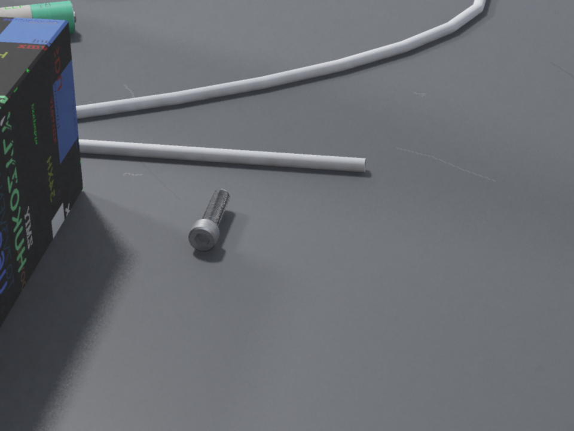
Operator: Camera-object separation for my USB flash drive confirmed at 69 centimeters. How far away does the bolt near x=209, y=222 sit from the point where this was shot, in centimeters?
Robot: 45.6 centimeters
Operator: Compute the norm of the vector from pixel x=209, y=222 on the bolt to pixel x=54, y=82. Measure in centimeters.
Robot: 6.7 centimeters
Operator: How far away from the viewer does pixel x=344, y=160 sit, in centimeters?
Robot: 50.4 centimeters
